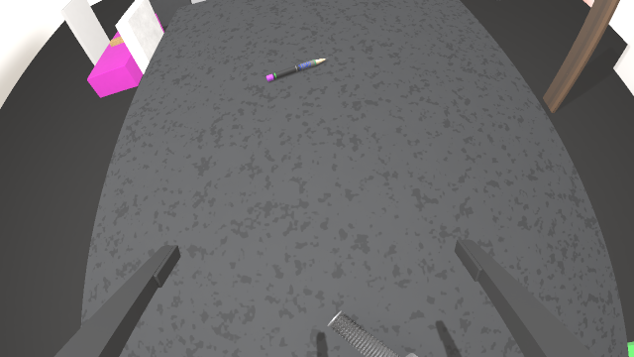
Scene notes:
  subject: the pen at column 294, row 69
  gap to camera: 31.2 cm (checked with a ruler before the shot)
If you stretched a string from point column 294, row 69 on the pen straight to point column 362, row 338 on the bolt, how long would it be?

27 cm

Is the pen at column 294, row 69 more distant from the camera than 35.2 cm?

No

